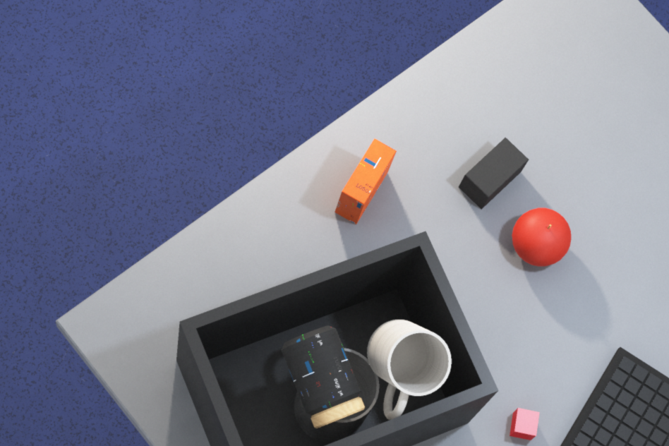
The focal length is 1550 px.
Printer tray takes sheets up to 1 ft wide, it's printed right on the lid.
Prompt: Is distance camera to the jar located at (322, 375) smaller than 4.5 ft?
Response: No.

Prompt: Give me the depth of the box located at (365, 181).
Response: Estimated at 6.2 ft.

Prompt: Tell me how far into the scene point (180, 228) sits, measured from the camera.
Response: The depth is 8.5 ft.

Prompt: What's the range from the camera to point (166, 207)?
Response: Close to 8.5 ft.

